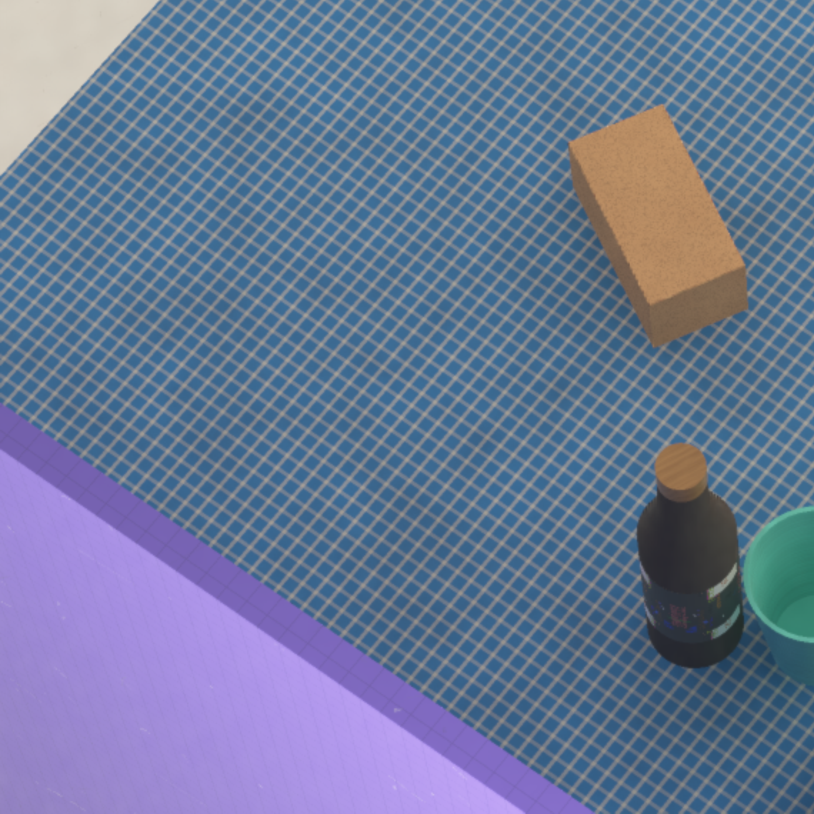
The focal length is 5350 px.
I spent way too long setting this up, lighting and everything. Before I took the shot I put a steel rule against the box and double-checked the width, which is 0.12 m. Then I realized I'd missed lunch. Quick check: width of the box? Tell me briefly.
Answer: The width across the box works out to 0.12 m.
